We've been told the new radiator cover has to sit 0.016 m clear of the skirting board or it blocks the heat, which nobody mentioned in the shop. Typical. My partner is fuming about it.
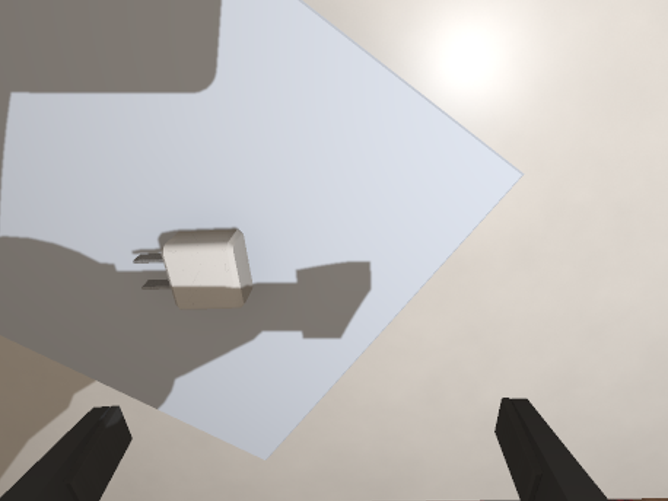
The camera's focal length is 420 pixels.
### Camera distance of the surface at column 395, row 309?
0.193 m

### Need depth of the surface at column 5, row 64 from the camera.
0.16 m

